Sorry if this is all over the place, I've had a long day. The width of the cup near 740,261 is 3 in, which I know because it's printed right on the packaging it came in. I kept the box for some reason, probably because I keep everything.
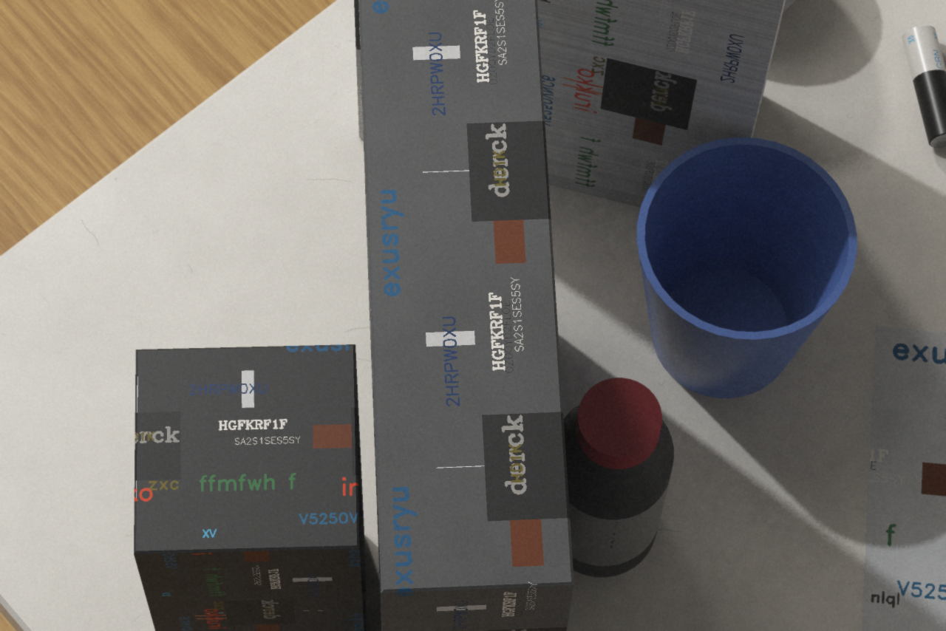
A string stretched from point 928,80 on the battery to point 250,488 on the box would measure 15 in.
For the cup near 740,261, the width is 3 in.
